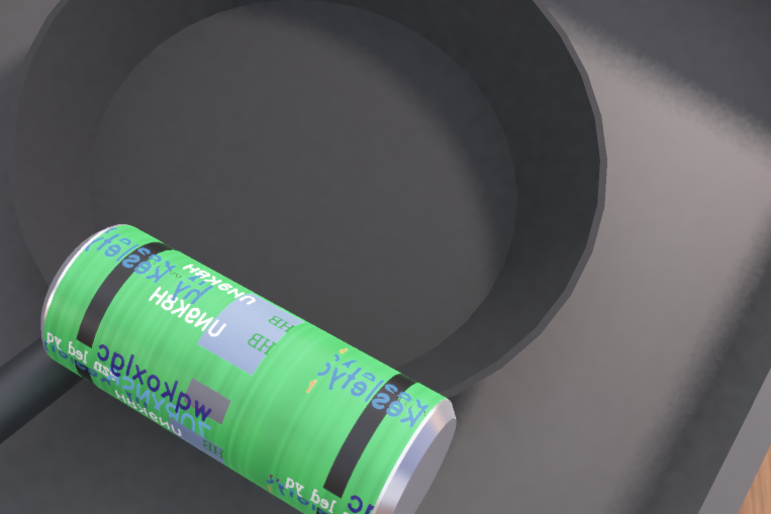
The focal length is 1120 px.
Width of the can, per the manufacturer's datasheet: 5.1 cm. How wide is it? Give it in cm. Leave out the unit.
5.1
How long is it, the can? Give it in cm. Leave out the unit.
13.6
